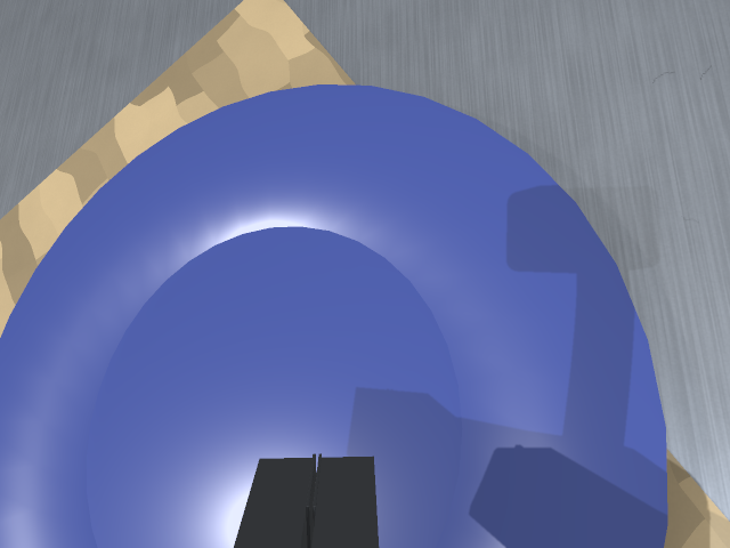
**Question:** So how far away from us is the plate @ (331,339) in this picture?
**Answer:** 8.4 inches

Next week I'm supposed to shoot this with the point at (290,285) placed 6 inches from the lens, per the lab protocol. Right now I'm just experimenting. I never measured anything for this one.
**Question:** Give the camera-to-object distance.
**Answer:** 9 inches

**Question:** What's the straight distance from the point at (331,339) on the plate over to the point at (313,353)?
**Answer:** 0.3 inches

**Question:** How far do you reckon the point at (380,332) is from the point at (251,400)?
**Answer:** 2.2 inches

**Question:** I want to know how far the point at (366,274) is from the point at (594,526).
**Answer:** 4.2 inches

